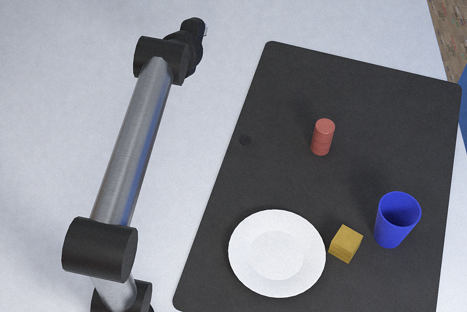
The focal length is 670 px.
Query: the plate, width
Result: 17.2 cm
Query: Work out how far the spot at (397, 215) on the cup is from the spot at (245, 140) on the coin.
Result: 33.2 cm
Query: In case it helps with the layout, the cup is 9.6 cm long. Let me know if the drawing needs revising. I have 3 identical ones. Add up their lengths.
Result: 28.8 cm
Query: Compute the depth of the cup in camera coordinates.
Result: 111.2 cm
